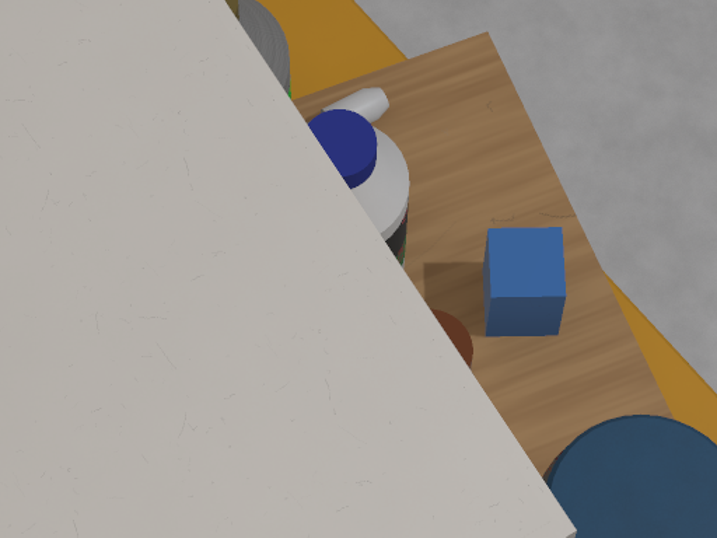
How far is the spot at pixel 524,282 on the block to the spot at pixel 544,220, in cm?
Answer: 6.6
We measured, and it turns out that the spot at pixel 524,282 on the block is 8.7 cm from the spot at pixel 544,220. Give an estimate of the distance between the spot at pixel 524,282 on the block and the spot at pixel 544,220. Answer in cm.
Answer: 8.7
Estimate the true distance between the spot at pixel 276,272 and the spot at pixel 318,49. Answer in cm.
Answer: 64.8
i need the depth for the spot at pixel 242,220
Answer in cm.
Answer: 96.1
